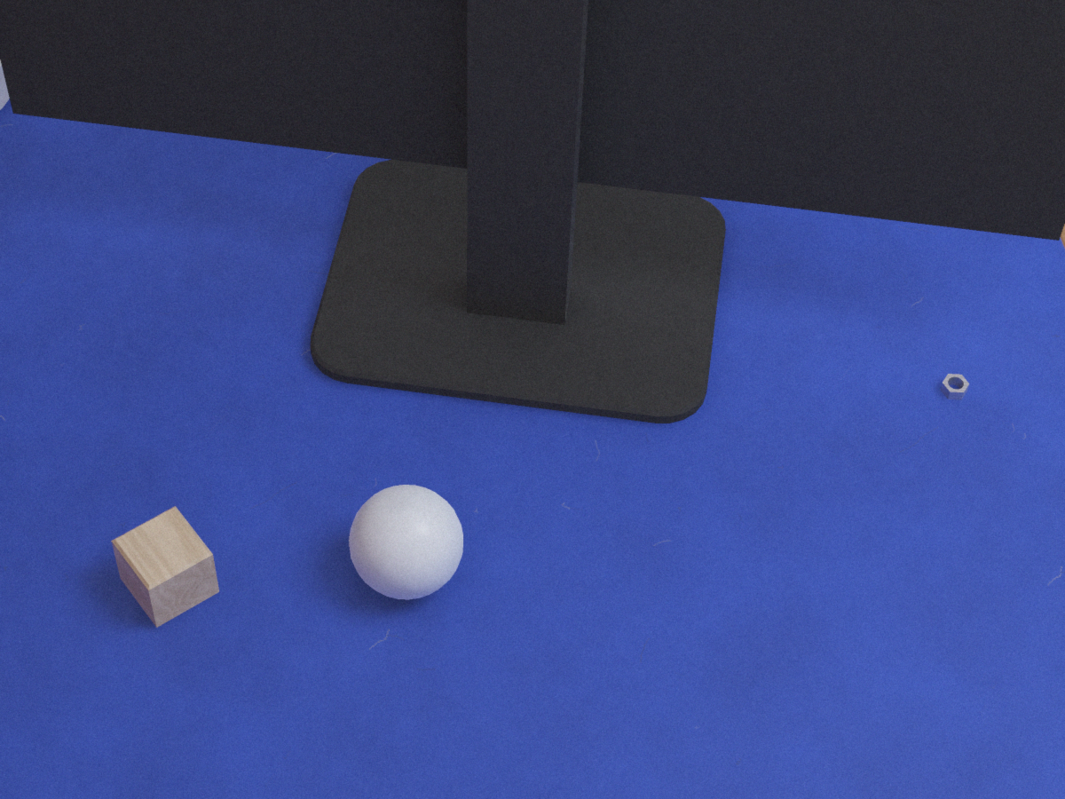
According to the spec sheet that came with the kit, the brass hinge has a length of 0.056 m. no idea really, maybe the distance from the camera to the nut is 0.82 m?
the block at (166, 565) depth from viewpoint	0.971 m
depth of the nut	1.1 m
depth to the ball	0.964 m
